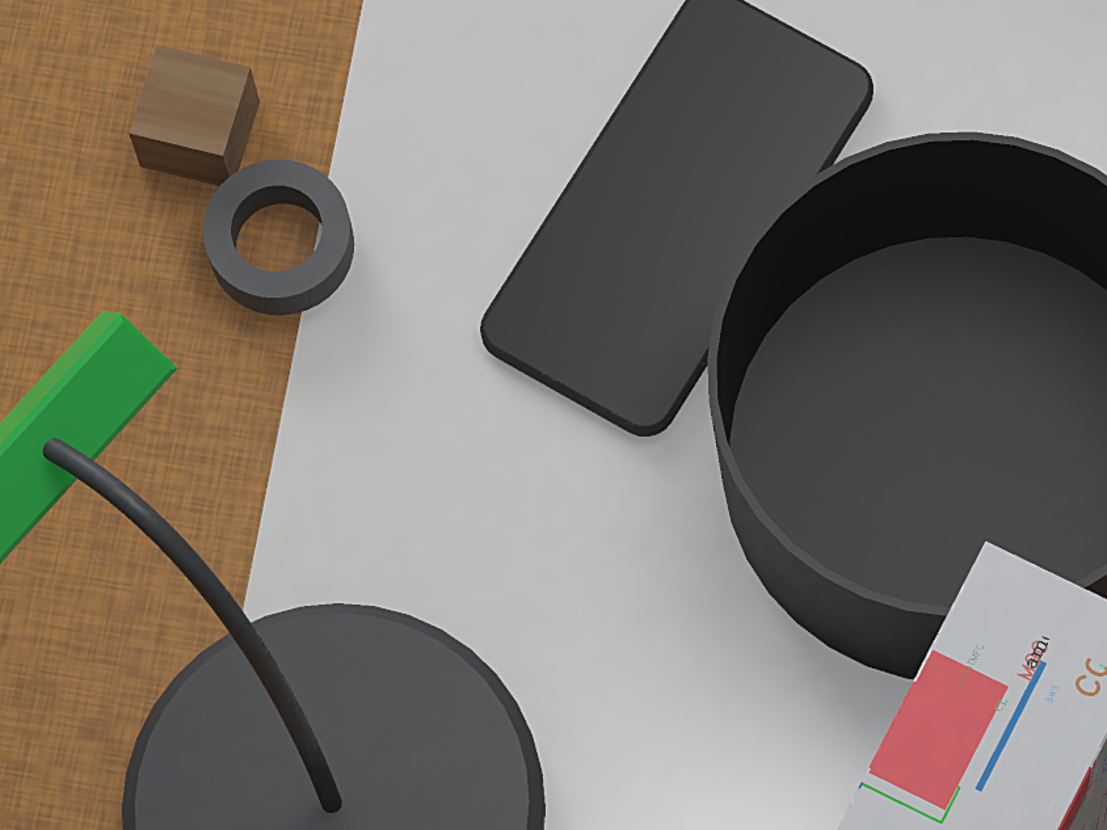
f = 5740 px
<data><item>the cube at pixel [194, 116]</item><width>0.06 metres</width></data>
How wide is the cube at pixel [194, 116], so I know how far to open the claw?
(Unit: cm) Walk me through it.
Actual span = 6.0 cm, as given
Answer: 6.0 cm
